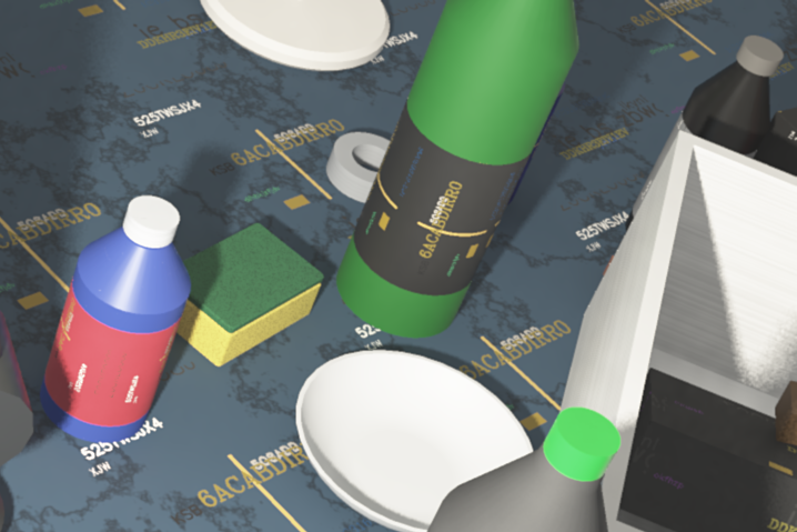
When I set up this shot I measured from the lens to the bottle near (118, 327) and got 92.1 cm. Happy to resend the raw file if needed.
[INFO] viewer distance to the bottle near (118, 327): 92.1 cm
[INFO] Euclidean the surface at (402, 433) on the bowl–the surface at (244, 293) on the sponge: 10.5 cm
